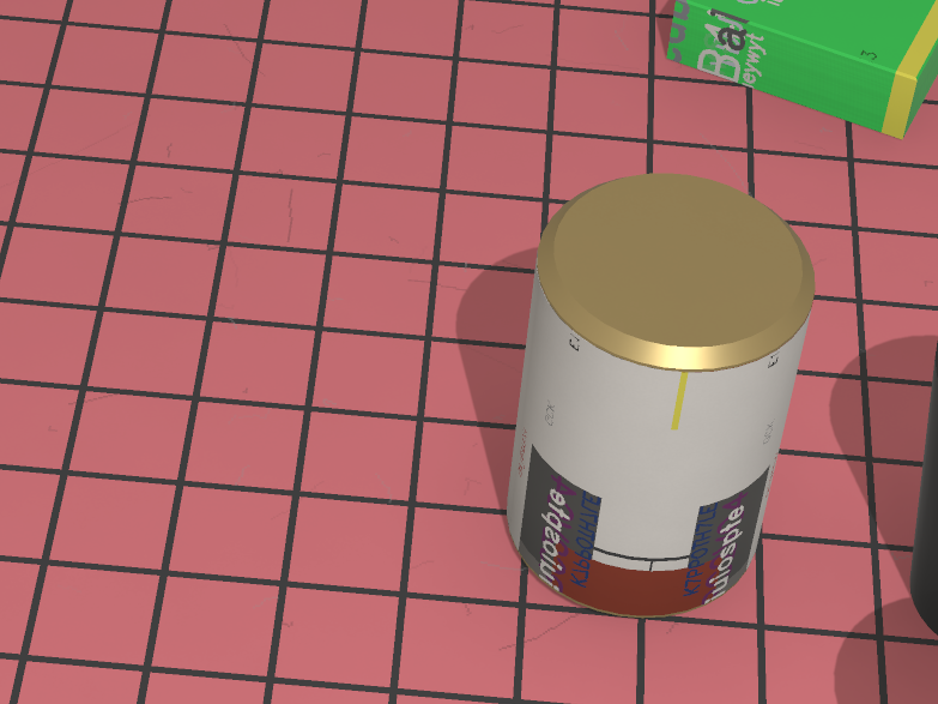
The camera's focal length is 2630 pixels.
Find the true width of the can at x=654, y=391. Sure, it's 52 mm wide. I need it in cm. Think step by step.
Actual size ≈ 5.2 cm (as stated)
There's nothing to calculate: the width is 5.2 cm.
